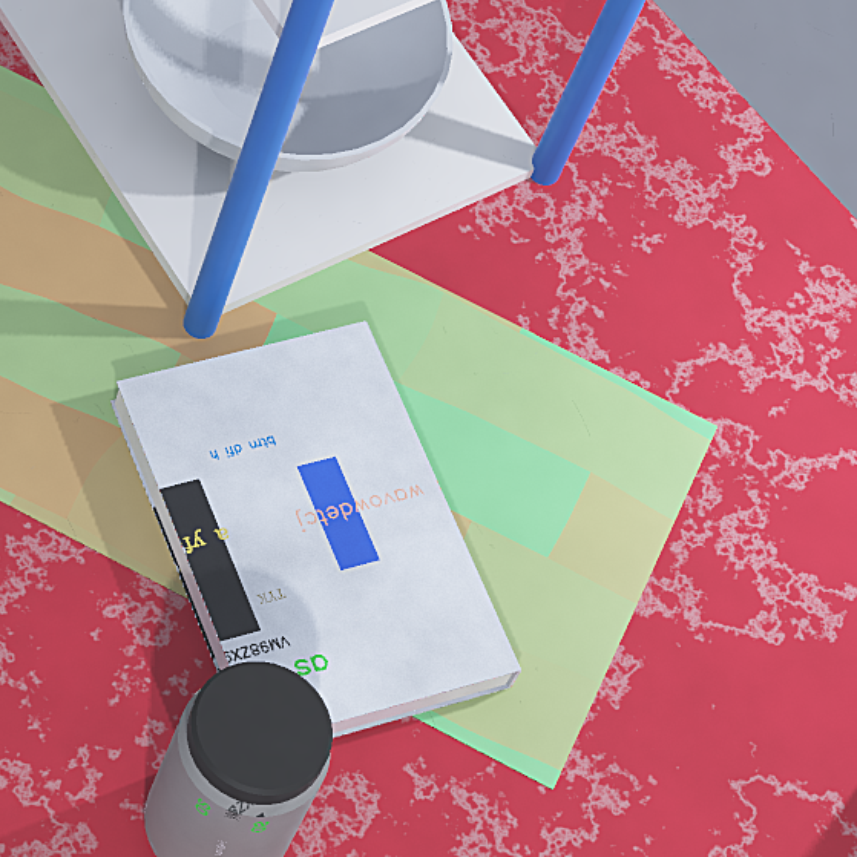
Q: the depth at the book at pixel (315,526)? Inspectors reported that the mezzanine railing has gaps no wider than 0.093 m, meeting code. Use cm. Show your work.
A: Physical size ≈ 20.4 cm
Opposite edges: (241, 351), (389, 721)
Size in pixels = √((389 - 241)² + (721 - 351)²) = 399 px
Focal length ≈ 3410 px
Depth = focal length · physical size / size in pixels = 3410 · 20.4 / 399 = 174.3 cm
